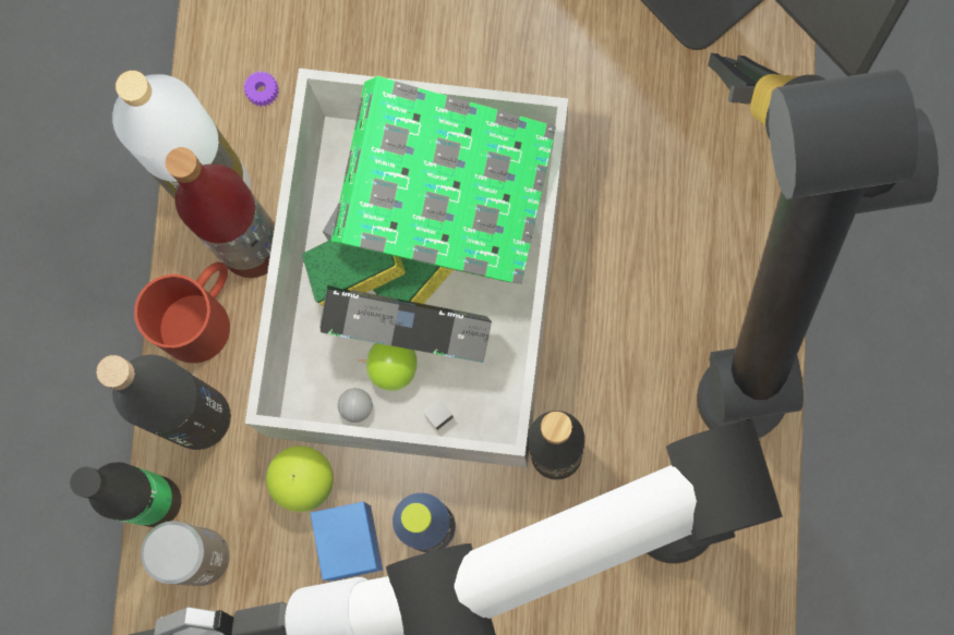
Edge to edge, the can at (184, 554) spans 6 centimeters.
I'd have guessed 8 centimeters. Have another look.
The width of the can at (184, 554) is 6 centimeters.
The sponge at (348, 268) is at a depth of 147 centimeters.
